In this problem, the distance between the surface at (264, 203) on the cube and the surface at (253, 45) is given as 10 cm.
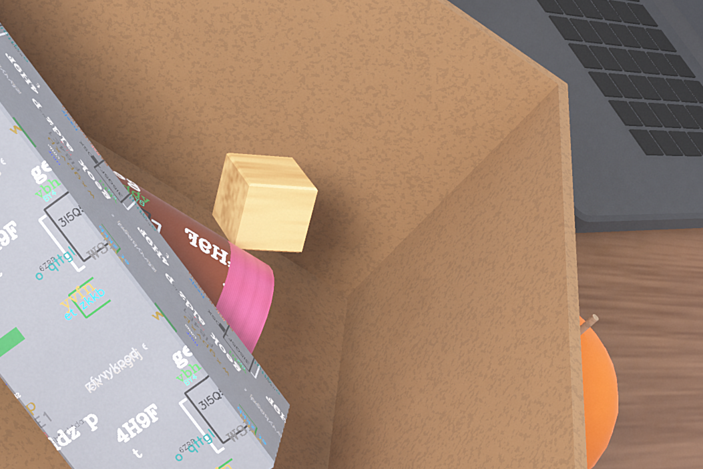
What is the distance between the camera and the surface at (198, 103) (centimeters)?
72 cm
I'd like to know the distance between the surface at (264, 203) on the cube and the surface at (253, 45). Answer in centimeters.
10 cm
